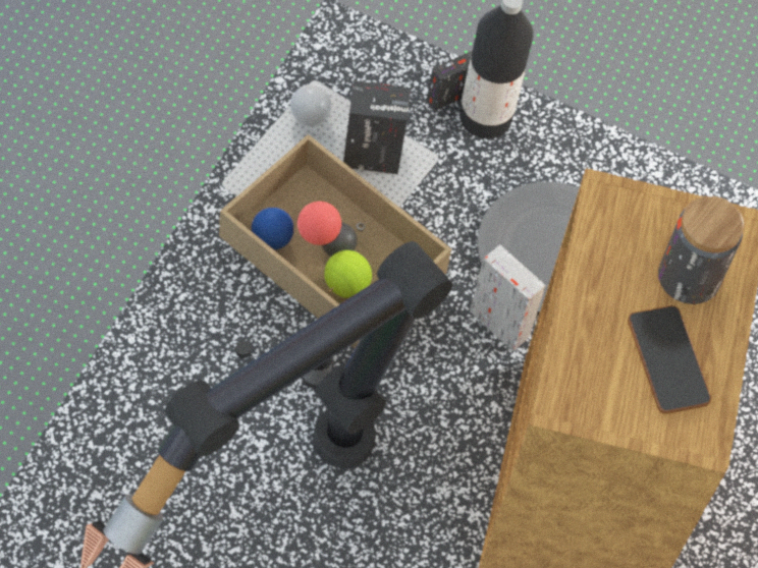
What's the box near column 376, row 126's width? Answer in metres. 0.09
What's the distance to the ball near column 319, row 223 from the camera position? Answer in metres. 3.07
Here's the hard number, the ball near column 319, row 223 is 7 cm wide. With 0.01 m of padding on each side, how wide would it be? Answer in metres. 0.09
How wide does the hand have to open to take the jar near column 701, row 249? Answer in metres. 0.09
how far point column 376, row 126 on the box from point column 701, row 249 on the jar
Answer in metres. 0.9
